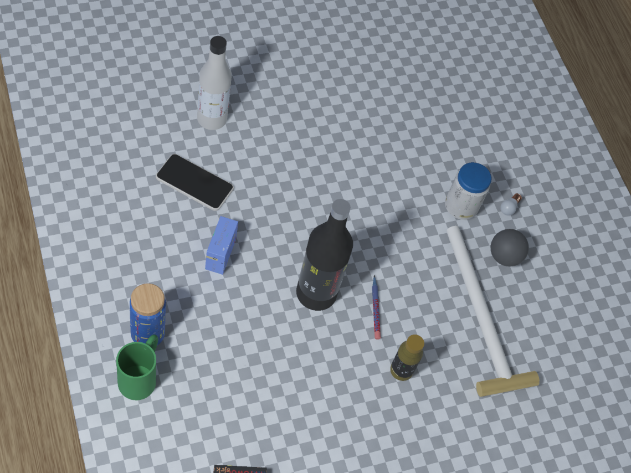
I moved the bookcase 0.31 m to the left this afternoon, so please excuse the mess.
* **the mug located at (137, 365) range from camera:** 1.9 m
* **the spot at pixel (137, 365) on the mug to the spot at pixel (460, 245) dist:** 0.6 m
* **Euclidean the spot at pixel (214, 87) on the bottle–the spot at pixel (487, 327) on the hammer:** 0.7 m
